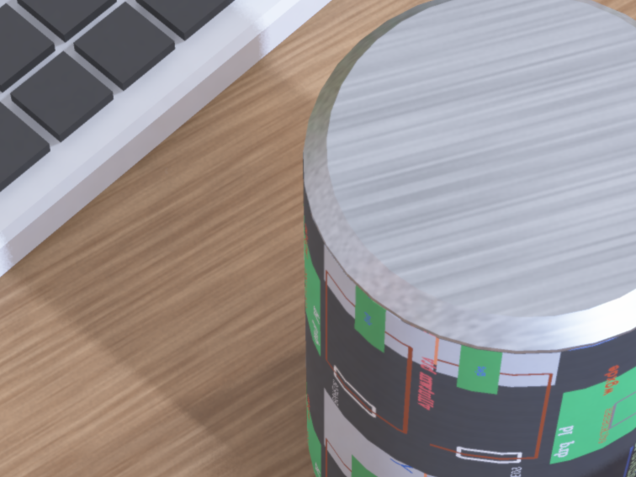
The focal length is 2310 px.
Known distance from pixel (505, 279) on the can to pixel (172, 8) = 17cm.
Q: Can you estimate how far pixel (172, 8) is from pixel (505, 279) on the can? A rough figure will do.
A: 17cm.
